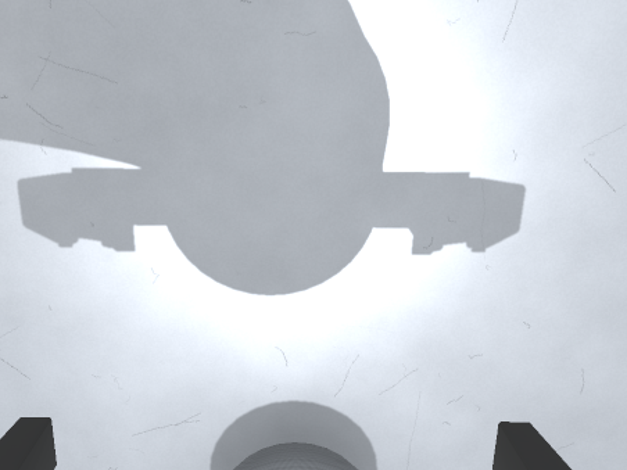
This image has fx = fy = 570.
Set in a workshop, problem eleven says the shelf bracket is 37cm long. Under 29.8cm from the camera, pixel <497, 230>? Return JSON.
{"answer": true}

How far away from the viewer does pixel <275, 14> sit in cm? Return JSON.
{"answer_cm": 17.8}

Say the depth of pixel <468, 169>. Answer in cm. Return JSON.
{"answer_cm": 19.7}

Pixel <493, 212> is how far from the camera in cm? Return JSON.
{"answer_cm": 20.3}

